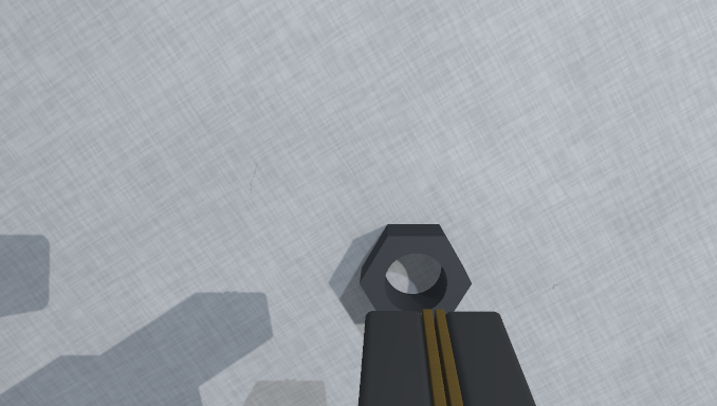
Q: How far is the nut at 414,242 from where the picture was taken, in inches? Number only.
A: 7.2
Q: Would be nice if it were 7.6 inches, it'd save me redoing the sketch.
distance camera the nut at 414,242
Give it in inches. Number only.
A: 7.2
